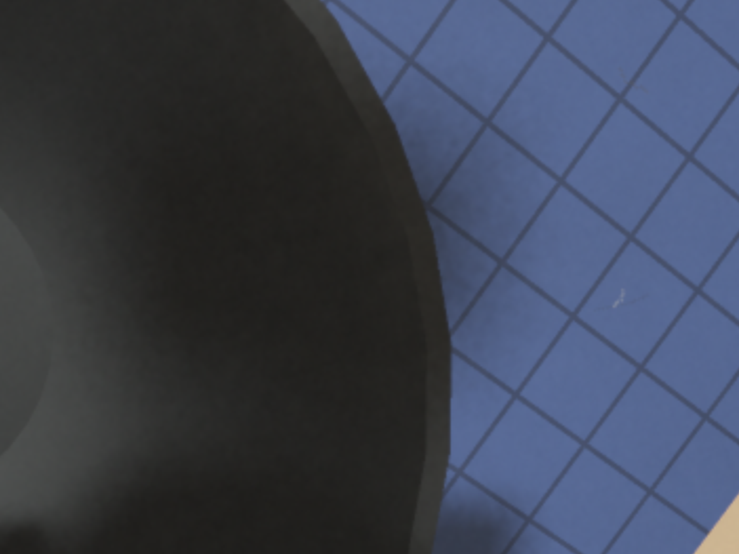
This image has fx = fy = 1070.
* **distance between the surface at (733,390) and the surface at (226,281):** 109 millimetres
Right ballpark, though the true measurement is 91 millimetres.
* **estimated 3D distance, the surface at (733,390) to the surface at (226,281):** 91 millimetres
